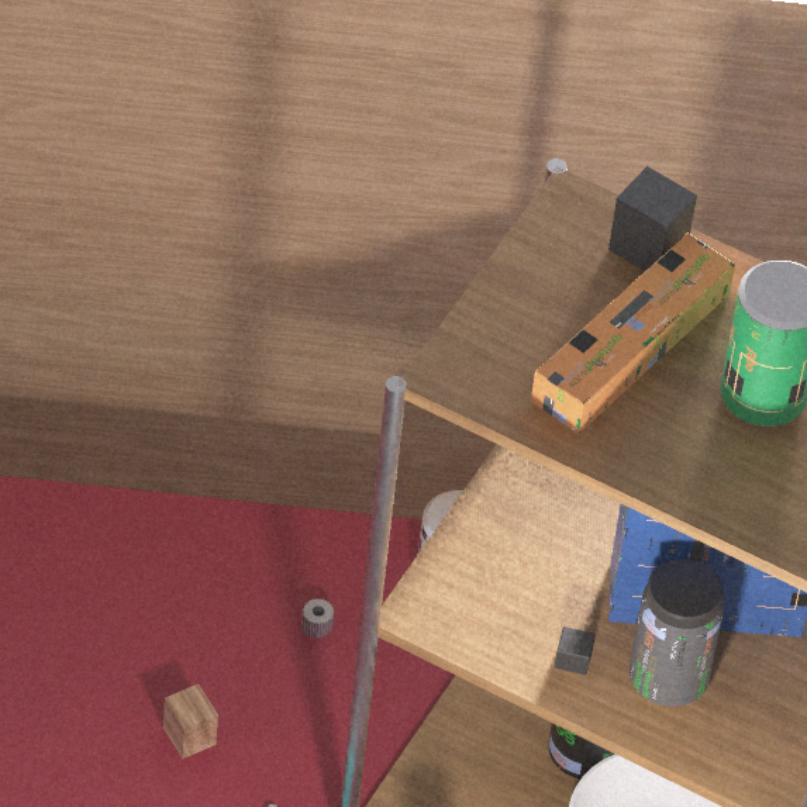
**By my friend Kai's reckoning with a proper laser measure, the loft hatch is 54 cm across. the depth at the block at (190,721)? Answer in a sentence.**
I'd say 413 cm.

